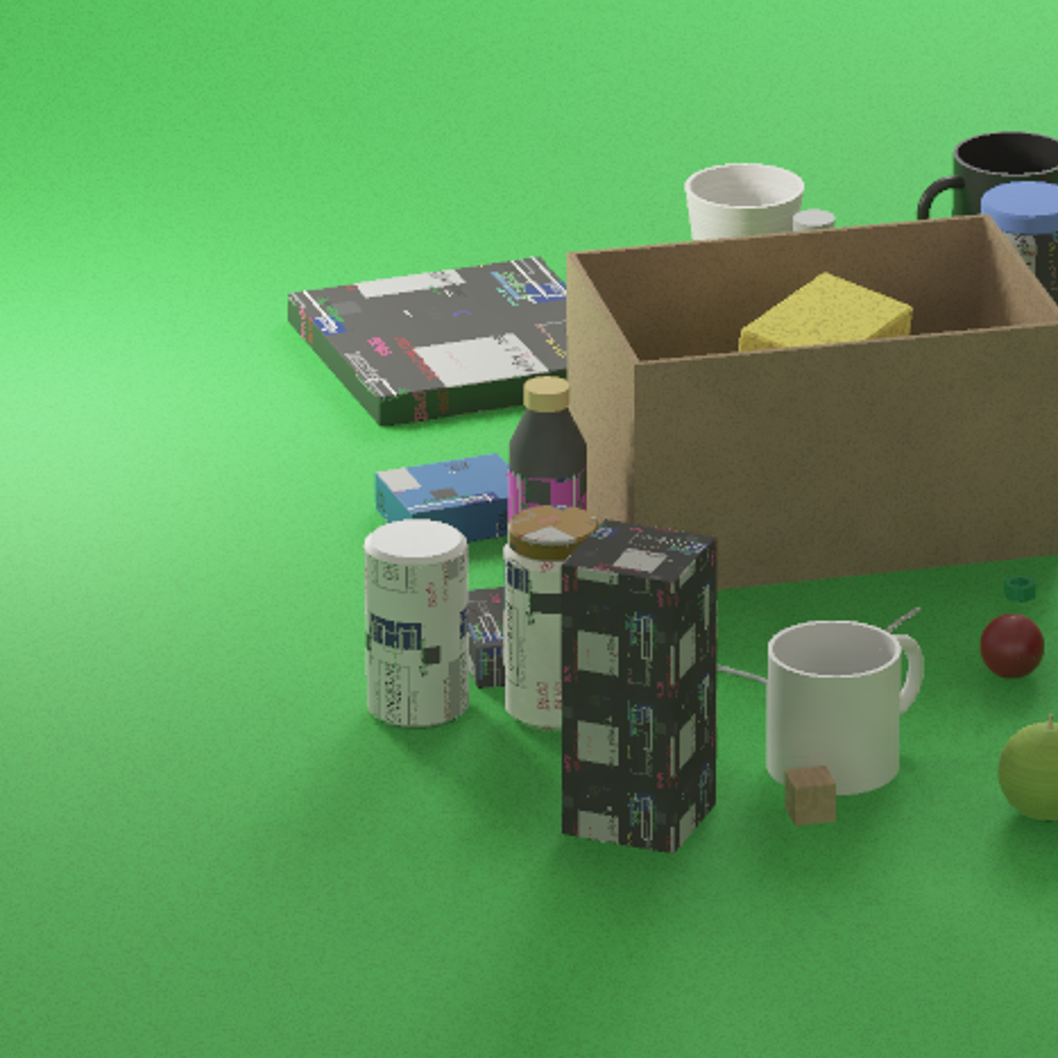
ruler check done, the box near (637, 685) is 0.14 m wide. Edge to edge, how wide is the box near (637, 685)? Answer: 0.14 m.
